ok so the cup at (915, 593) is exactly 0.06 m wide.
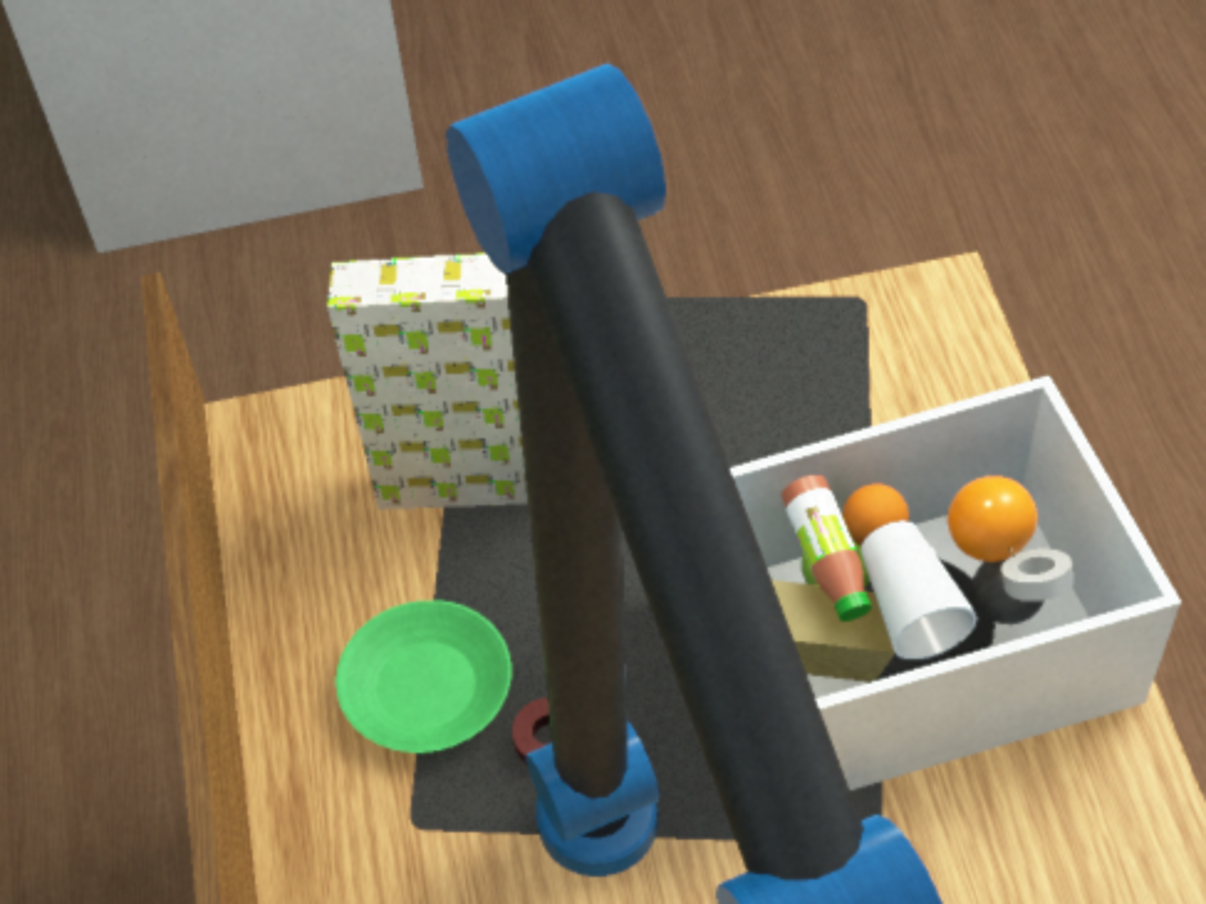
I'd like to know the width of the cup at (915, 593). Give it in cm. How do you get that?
Real size = 6.0 cm (as stated)
There's nothing to calculate: the width is 6.0 cm.
